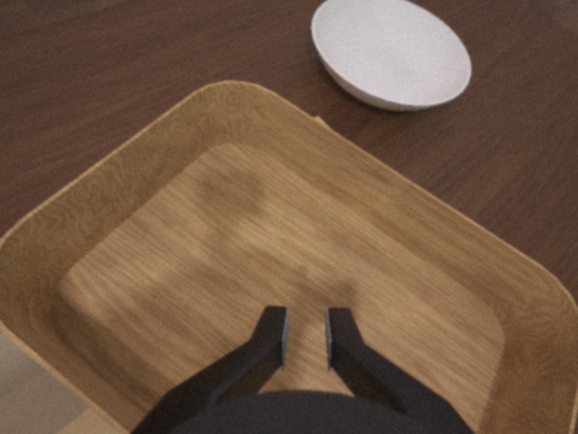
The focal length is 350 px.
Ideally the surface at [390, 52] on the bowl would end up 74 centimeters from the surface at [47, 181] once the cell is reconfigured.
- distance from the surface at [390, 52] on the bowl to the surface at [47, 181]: 36 centimeters.
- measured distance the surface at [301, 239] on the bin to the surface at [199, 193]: 9 centimeters.
